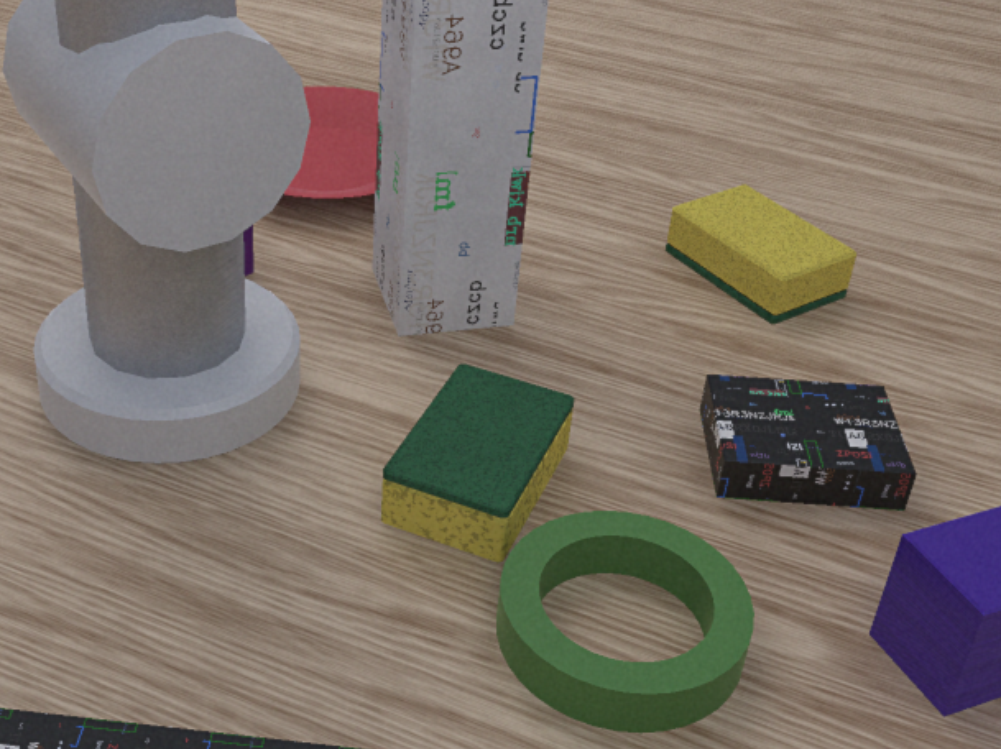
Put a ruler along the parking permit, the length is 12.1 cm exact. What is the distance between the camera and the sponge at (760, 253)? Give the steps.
Real size ≈ 10.8 cm
Edges: (679, 206), (834, 300)
Size in the image = √((834 − 679)² + (300 − 206)²) = 181 px
Focal length ≈ 1410 px
Distance = focal length × real size / size in the image = 1410 × 10.8 / 181 = 84.1 cm
